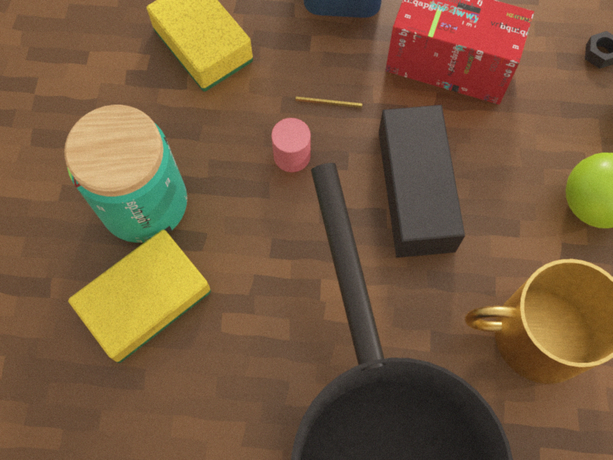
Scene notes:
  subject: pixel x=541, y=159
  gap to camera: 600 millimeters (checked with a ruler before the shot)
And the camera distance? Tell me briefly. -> Pixel x=541, y=159 is at a depth of 600 millimeters.
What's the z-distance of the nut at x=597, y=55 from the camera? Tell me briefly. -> Seen from the camera, the nut at x=597, y=55 lies at a depth of 618 millimeters.
